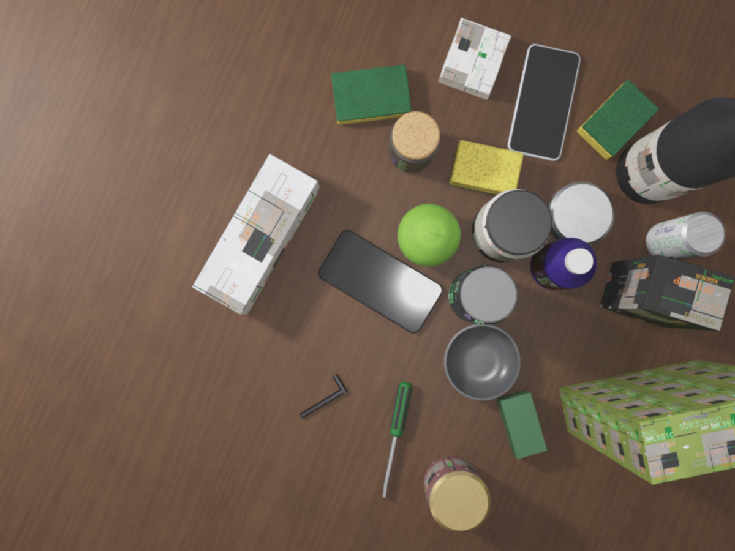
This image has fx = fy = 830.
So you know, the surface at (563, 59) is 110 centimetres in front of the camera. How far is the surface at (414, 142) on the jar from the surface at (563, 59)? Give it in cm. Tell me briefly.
26.1 centimetres
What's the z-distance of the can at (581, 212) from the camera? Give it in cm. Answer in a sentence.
The depth is 106.6 centimetres.
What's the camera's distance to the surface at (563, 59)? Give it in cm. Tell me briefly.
110 centimetres.
